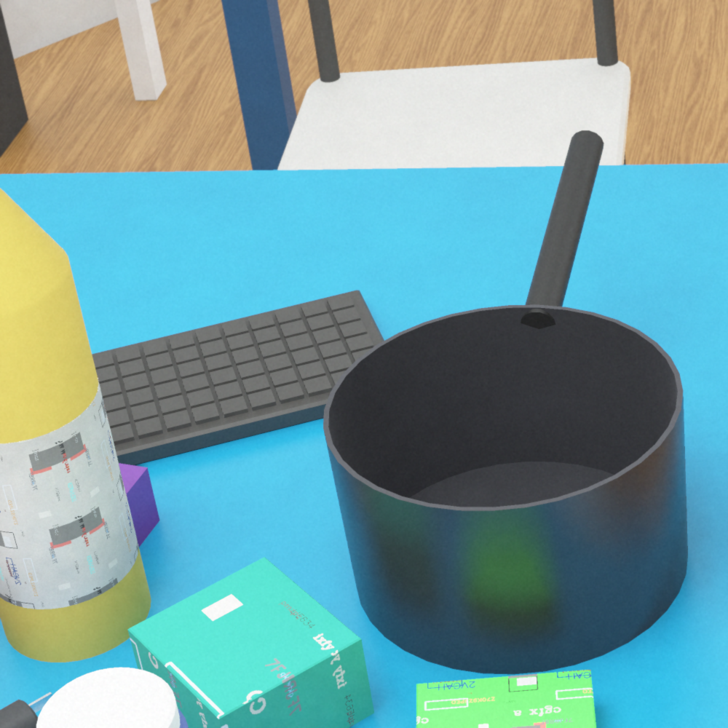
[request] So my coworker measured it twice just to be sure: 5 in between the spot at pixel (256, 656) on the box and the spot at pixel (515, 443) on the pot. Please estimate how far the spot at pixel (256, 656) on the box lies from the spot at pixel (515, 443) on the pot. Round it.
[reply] 5 in
